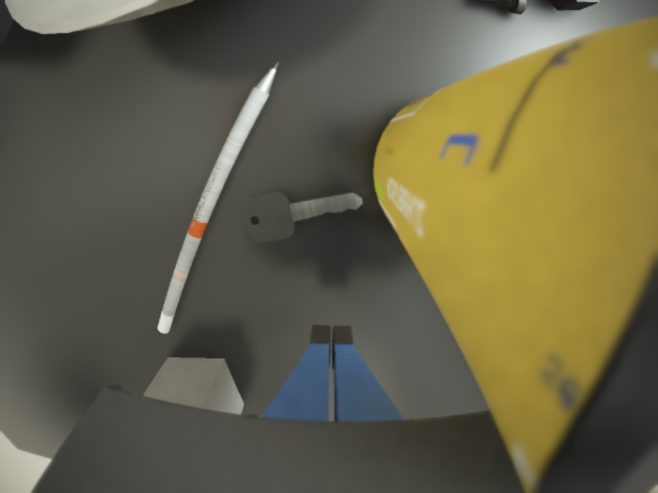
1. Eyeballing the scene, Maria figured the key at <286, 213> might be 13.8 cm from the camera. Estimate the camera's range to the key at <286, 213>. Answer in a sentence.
The key at <286, 213> sits about 12.5 cm away.
